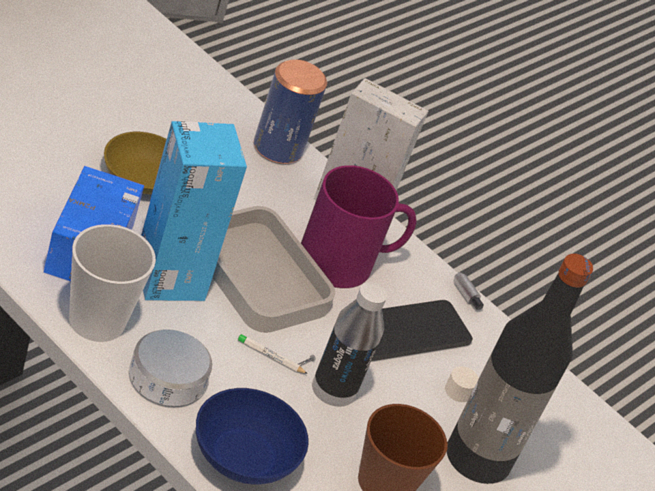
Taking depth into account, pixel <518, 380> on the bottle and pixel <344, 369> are 0.2 metres apart.
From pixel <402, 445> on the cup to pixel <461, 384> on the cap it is 0.13 metres.
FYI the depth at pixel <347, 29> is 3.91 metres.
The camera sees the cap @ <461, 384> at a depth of 1.84 metres.
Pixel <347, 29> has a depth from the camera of 3.91 metres.
